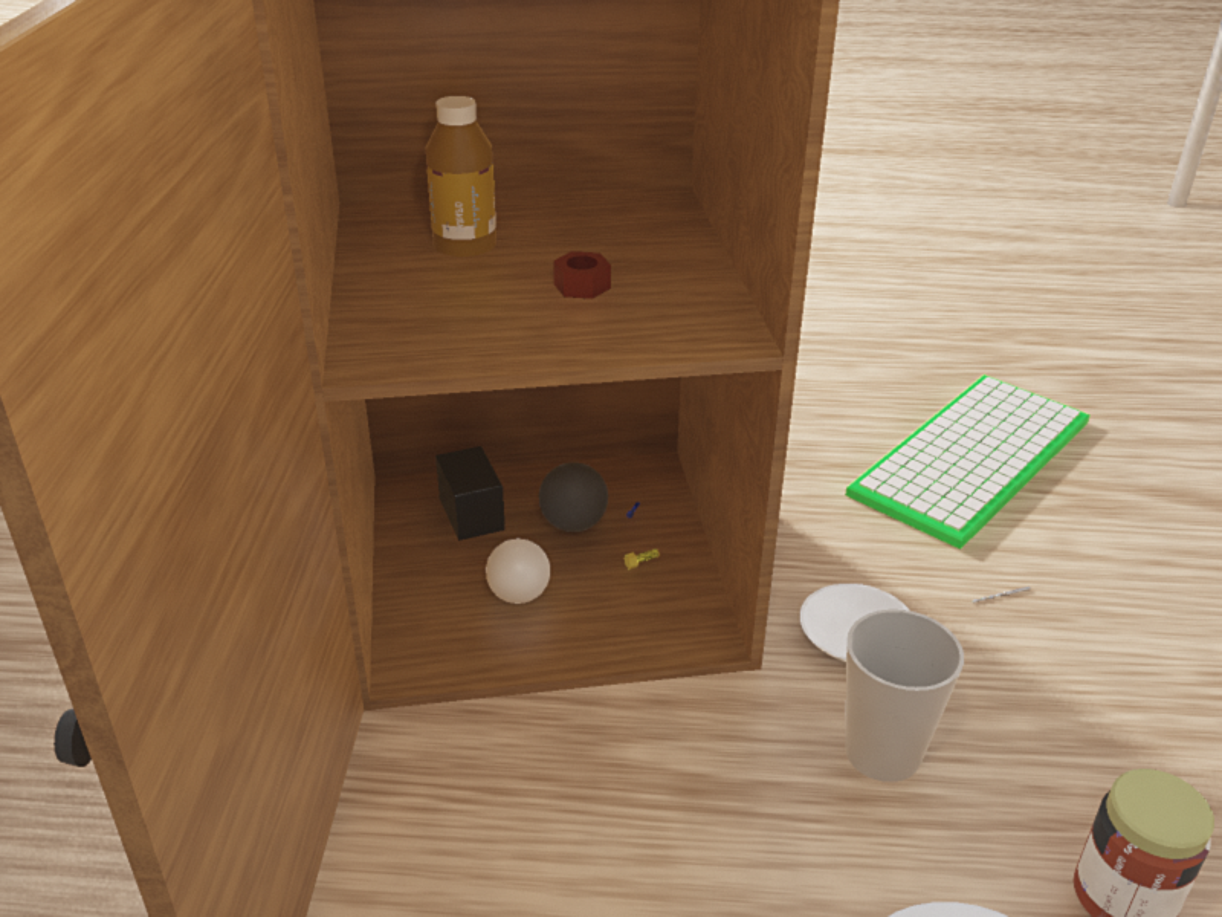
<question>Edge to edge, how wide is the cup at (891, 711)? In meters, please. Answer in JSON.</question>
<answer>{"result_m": 0.073}</answer>
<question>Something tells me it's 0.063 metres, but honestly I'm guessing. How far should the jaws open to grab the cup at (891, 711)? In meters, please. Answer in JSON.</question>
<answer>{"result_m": 0.073}</answer>
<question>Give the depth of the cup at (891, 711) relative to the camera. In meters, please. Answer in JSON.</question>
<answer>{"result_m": 0.844}</answer>
